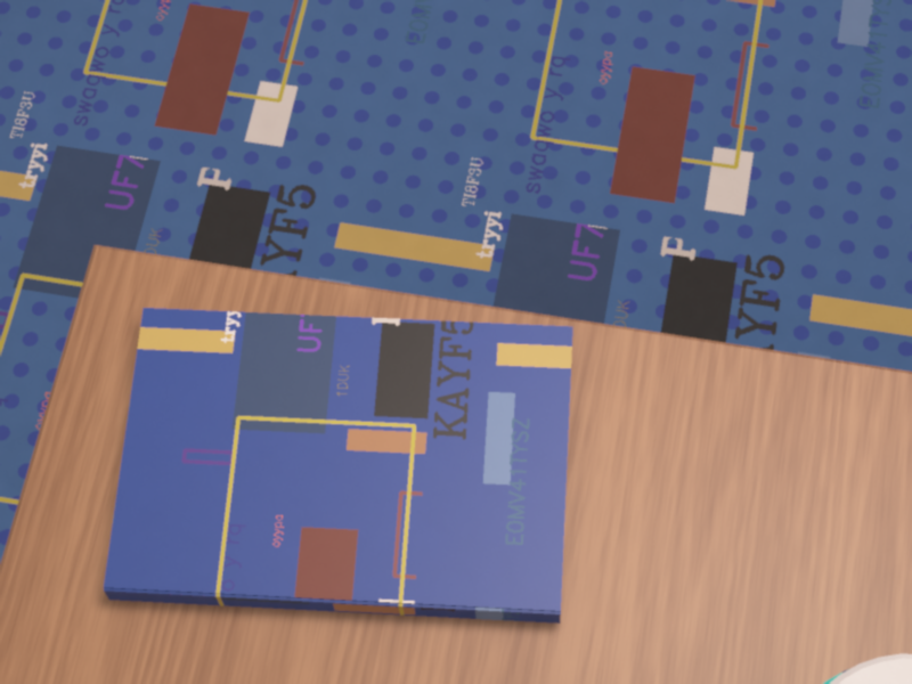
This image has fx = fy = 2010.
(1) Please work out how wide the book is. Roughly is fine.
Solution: I'd put it at 12 centimetres.
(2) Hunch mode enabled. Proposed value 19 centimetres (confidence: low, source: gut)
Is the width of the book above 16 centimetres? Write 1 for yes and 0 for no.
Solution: 0
